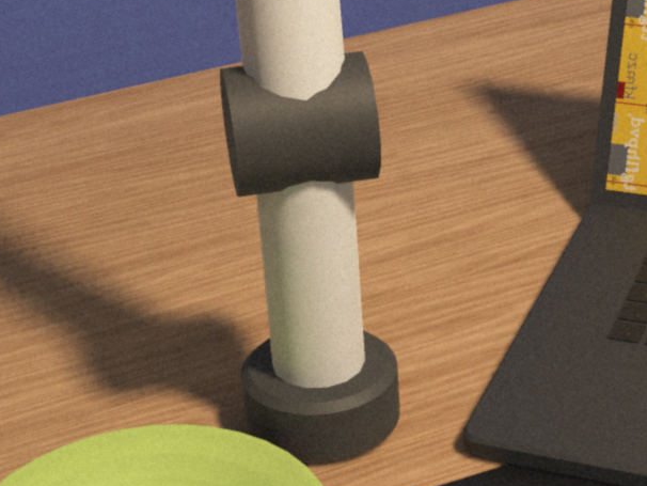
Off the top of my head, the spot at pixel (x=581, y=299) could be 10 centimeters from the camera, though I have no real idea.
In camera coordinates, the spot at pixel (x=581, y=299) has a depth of 87 centimeters.
